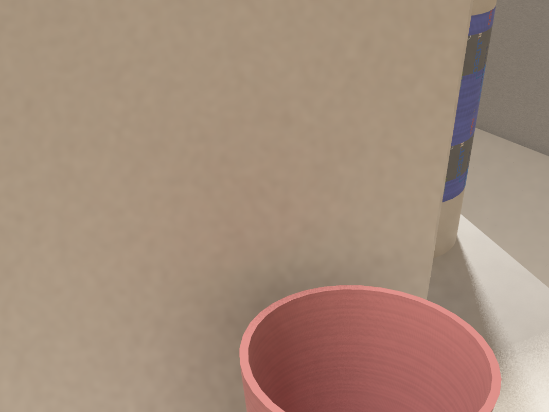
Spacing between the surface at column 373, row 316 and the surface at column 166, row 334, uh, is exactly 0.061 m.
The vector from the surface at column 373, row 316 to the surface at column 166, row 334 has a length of 0.061 m.
